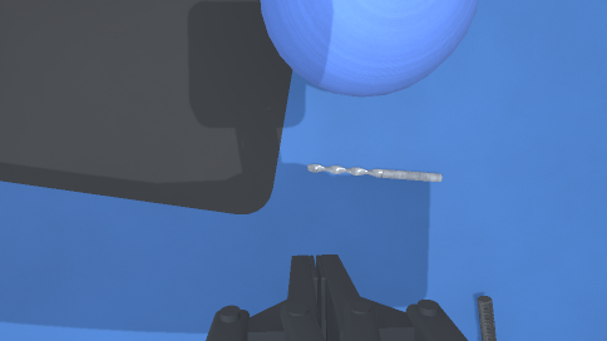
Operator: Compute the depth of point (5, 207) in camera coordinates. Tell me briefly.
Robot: The distance from the camera to point (5, 207) is 0.17 m.
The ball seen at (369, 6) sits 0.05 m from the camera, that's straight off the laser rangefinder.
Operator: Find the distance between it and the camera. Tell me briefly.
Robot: The distance between the lens and the ball seen at (369, 6) is 0.05 m.
